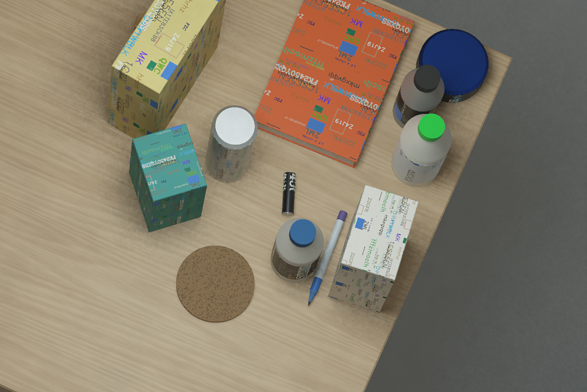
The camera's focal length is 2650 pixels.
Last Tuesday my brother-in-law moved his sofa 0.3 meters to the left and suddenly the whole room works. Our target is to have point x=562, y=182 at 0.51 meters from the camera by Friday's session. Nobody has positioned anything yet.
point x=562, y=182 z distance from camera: 4.16 meters
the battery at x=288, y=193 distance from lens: 3.14 meters
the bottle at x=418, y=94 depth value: 3.1 meters
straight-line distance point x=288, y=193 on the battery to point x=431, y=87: 0.22 meters
